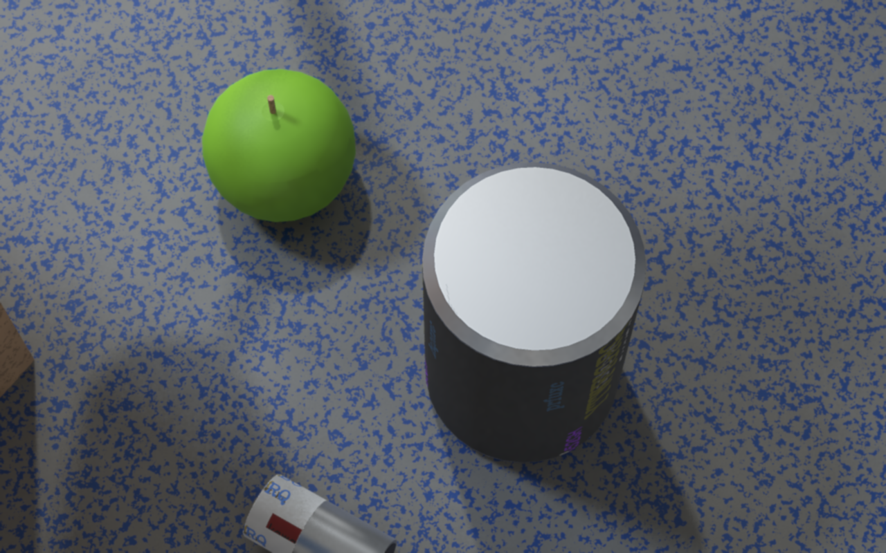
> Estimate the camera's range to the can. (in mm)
574 mm
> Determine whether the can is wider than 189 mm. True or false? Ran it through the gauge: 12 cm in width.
False
